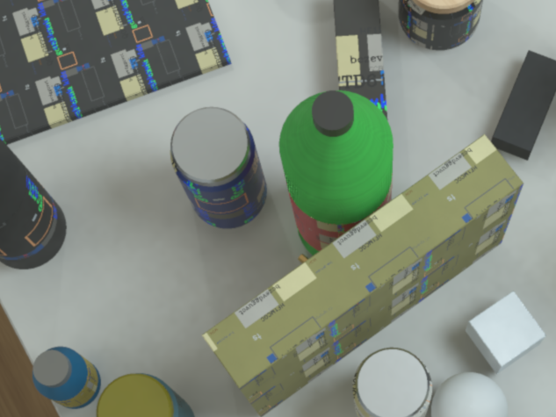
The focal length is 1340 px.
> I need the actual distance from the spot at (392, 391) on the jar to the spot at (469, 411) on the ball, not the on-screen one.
approximately 0.08 m
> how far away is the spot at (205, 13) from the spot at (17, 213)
approximately 0.303 m
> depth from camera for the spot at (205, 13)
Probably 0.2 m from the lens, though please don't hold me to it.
approximately 1.303 m
